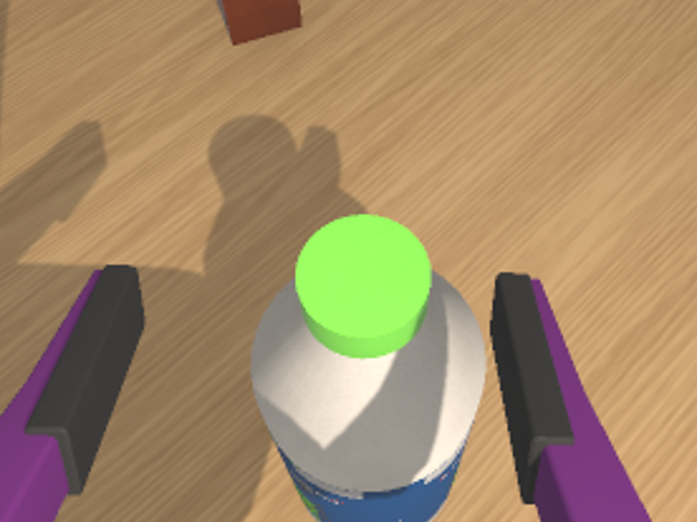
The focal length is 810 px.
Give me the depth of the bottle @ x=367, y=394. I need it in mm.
197
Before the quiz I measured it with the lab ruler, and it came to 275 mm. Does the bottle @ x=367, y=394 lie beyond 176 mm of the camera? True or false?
True.
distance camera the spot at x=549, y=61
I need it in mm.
593
